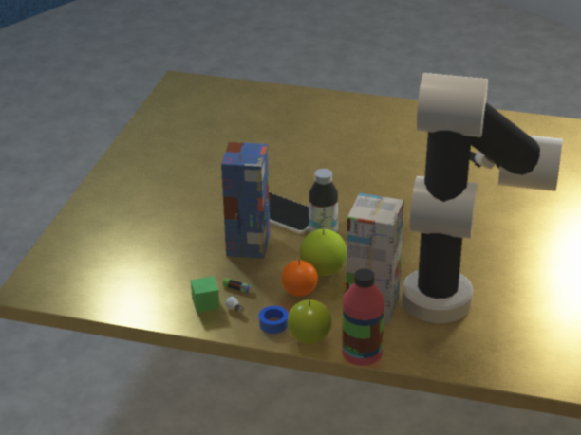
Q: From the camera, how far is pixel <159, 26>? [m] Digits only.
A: 4.3
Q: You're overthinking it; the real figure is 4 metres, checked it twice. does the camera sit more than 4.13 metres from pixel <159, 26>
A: nope
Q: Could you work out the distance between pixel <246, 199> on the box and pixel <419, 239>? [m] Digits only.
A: 0.31
